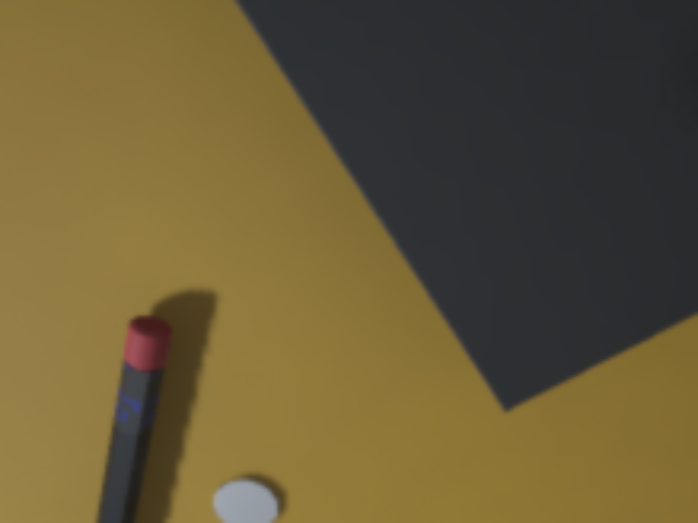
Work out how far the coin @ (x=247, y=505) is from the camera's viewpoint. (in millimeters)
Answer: The distance between the lens and the coin @ (x=247, y=505) is 227 mm.
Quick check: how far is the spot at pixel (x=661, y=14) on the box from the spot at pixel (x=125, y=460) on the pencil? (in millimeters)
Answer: The 3D distance between the spot at pixel (x=661, y=14) on the box and the spot at pixel (x=125, y=460) on the pencil comes to 171 mm.
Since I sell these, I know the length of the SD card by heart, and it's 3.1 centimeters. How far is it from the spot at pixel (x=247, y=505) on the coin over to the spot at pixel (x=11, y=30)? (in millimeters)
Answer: From the spot at pixel (x=247, y=505) on the coin to the spot at pixel (x=11, y=30) it is 135 mm.
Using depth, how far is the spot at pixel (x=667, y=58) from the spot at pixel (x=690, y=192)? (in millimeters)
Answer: As the crow flies, the spot at pixel (x=667, y=58) to the spot at pixel (x=690, y=192) is 27 mm.
